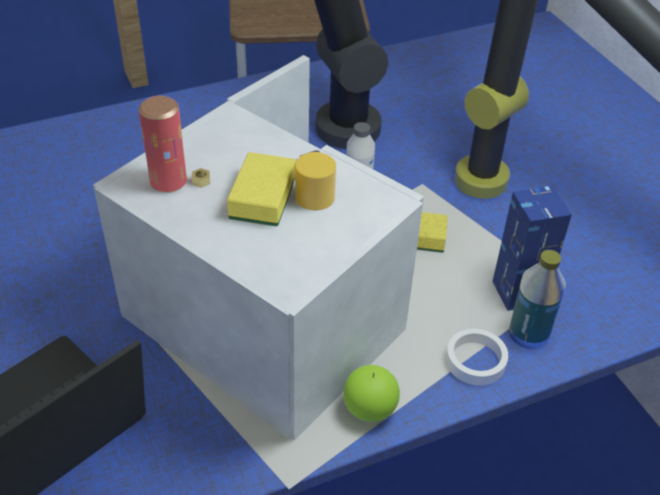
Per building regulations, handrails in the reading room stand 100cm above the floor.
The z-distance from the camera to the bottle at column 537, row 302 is 132.1cm.
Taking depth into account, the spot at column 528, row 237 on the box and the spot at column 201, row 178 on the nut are 50.8cm apart.
